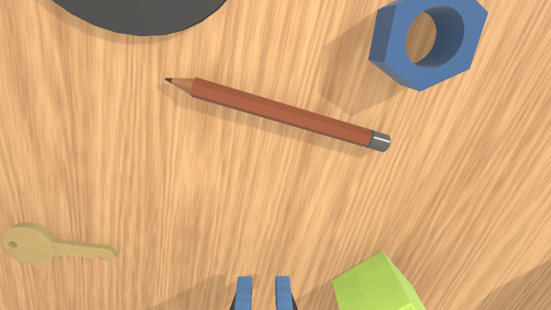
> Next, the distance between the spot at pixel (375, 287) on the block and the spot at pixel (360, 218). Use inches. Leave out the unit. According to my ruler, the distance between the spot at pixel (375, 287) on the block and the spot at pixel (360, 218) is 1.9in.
1.9
